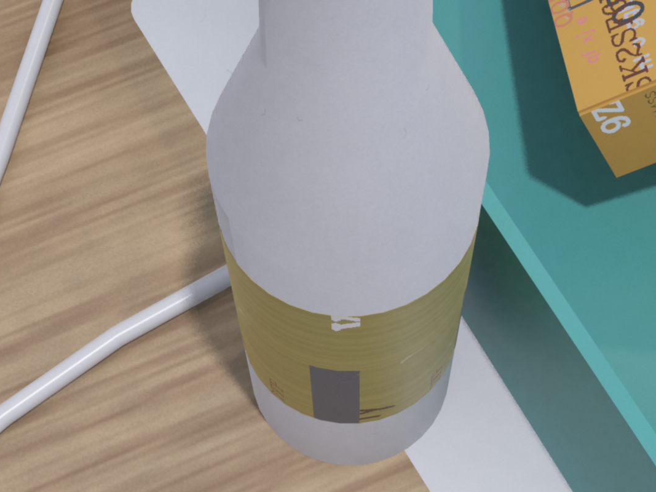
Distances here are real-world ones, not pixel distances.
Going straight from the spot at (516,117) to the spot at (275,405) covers 13.5 cm.
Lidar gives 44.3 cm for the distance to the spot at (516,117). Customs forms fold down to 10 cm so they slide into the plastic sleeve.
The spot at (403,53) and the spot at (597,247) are 20.5 cm apart.
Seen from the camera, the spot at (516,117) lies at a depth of 44.3 cm.
